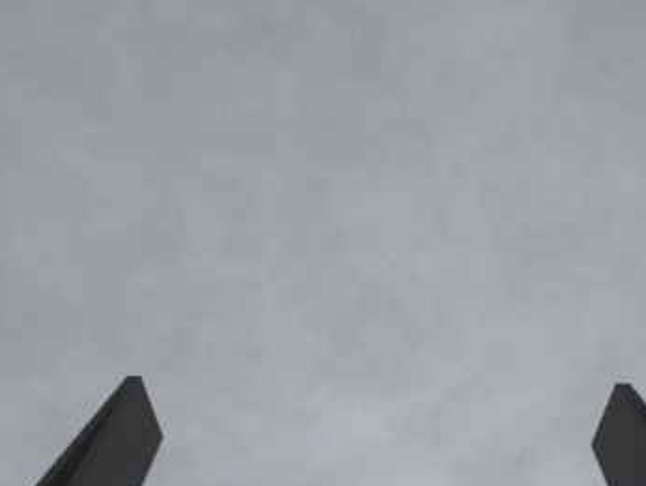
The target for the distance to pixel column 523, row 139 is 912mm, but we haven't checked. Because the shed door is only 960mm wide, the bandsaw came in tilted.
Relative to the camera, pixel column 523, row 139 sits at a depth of 175mm.
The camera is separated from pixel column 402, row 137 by 177mm.
